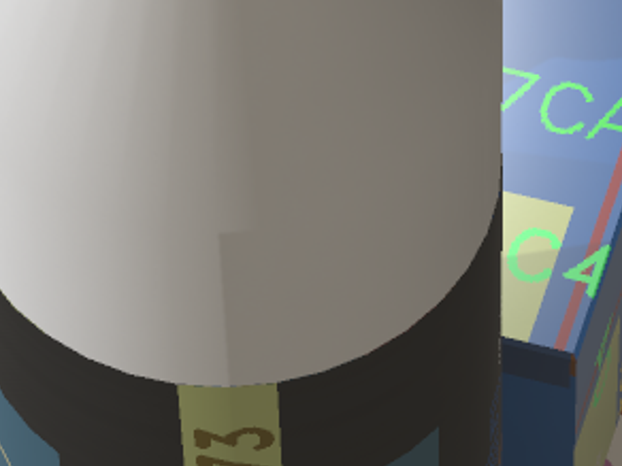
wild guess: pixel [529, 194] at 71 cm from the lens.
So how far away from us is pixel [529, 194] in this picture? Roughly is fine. 83 cm
